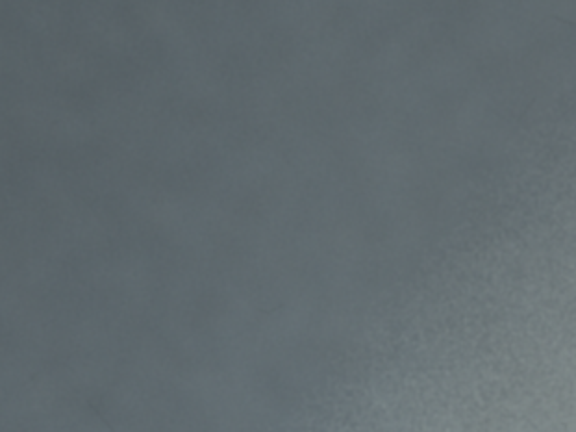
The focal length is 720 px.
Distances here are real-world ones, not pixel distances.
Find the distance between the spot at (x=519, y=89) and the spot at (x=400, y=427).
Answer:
Around 124 mm, point to point.
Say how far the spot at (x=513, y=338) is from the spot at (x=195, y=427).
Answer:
Around 119 mm.
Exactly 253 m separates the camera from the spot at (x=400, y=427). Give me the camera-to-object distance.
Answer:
It looks closer to 253 mm, so I'd double-check that 253 m.
